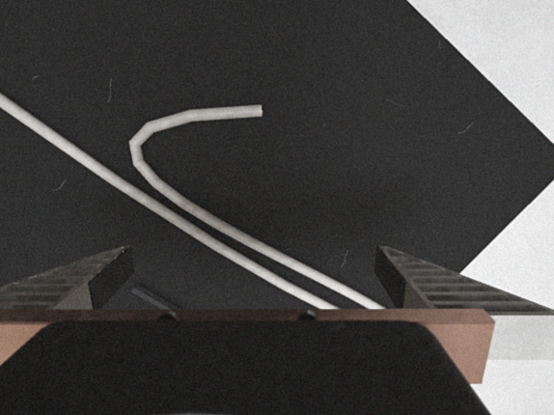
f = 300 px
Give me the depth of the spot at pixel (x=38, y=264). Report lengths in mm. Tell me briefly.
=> About 182 mm.
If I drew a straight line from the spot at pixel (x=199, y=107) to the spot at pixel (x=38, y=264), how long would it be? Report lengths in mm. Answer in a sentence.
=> They're about 135 mm apart.
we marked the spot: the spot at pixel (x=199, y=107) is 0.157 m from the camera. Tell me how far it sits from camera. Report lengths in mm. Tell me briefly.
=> 157 mm.
